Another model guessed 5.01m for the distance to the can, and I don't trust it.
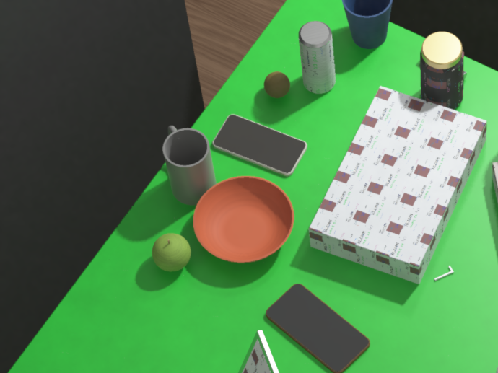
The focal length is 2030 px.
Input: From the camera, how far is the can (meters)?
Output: 3.23m or so.
